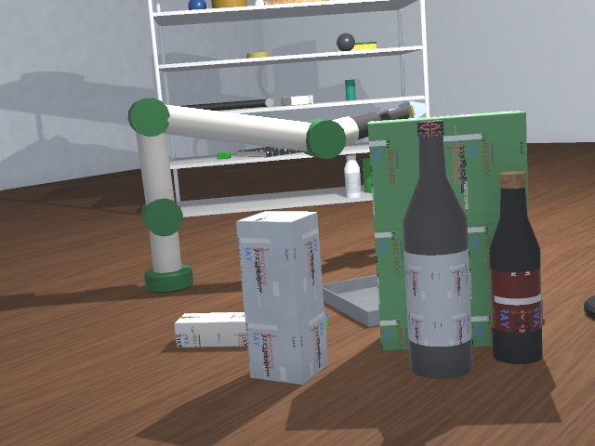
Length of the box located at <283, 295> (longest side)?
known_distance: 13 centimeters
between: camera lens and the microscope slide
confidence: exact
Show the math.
Depth ≈ 91.2 cm
Endpoints: (276, 211), (288, 382)
Size in the image = √((288 − 276)² + (382 − 211)²) = 171 px
Focal length ≈ 750 px
Actual size = depth × size in the image / focal length = 91.2 × 171 / 750 = 20.8 cm
